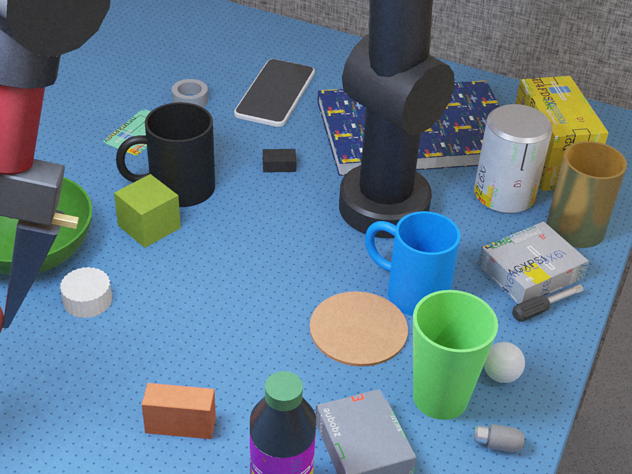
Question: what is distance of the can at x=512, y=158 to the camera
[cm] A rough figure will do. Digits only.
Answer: 111

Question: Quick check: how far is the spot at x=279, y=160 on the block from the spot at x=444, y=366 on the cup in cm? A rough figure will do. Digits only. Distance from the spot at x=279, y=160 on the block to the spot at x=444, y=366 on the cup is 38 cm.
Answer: 38

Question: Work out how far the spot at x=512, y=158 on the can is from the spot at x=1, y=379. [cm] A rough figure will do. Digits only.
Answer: 54

